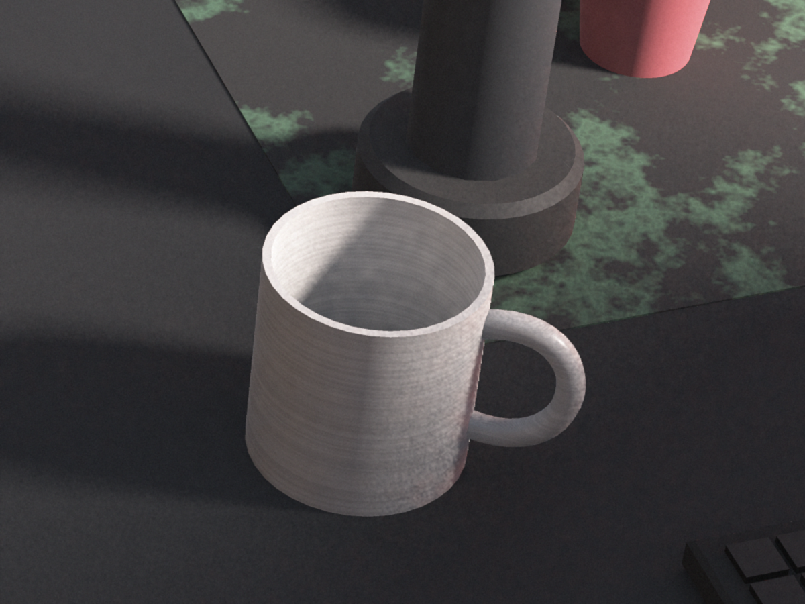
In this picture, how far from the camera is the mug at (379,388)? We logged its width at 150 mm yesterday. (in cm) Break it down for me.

Physical span = 15.0 cm (given)
Opposite edges: (253, 343), (584, 374)
Span in the image = √((584 - 253)² + (374 - 343)²) = 332 px
Focal length ≈ 3220 px
Depth = focal length · physical span / span in the image = 3220 · 15.0 / 332 = 145.5 cm
